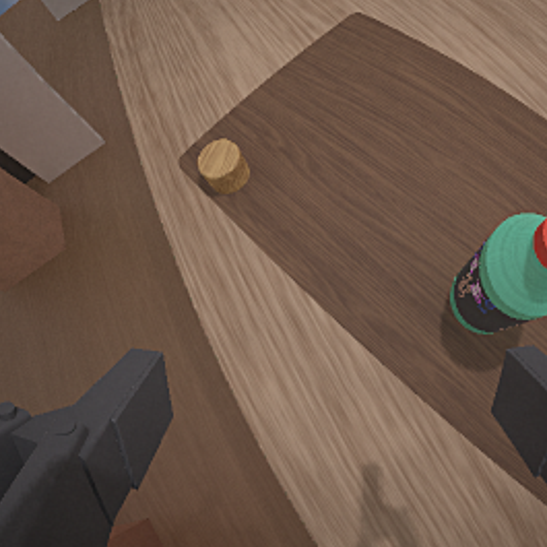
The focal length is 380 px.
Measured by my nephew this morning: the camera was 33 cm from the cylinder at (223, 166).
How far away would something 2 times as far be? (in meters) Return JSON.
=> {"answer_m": 0.66}
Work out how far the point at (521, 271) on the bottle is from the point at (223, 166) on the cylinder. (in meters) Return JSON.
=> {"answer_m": 0.256}
